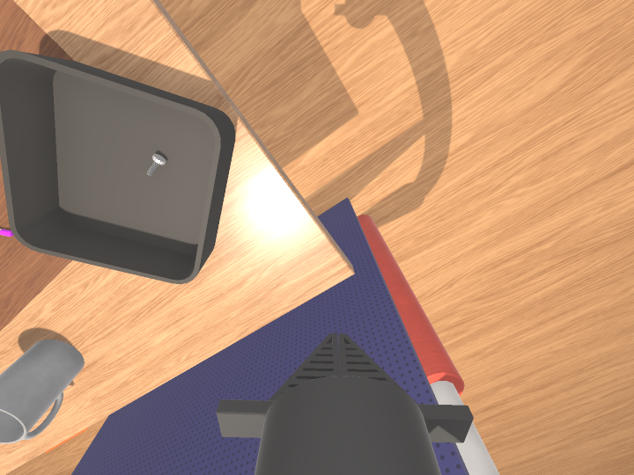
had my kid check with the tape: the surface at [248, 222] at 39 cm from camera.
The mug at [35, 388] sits 41 cm from the camera.
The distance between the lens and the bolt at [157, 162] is 34 cm.
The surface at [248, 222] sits 39 cm from the camera.
